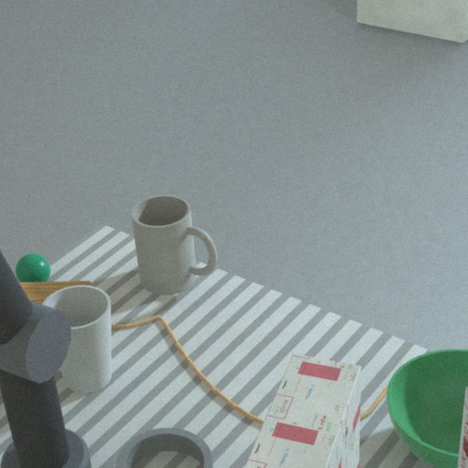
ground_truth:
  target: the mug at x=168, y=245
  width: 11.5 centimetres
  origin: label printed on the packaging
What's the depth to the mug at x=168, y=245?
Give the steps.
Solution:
Actual size = 11.5 cm (given)
Edge pixels: (135, 248), (210, 238)
Size in the image = √((210 − 135)² + (248 − 238)²) = 76 px
Focal length ≈ 1000 px
Depth = focal length × actual size ÷ size in the image = 1000 × 11.5 ÷ 76 = 151.3 cm
